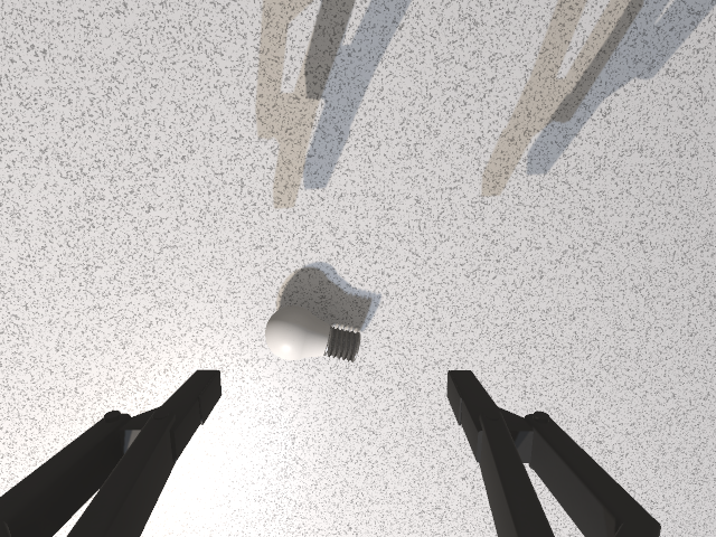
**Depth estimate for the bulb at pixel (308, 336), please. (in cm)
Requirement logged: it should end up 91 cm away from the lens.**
about 21.4 cm

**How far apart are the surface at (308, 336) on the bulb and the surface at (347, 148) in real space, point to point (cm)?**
about 9.7 cm

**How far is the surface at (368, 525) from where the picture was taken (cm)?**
about 28 cm

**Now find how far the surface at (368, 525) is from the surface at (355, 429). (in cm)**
about 7.5 cm

